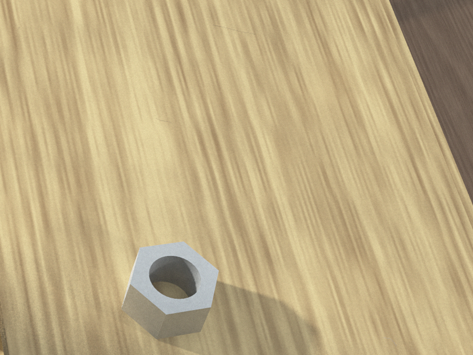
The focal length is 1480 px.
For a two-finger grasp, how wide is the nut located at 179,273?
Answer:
~2.6 centimetres
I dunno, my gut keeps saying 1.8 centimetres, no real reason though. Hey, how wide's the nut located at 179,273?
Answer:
~2.6 centimetres
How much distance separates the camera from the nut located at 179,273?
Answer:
~46.6 centimetres
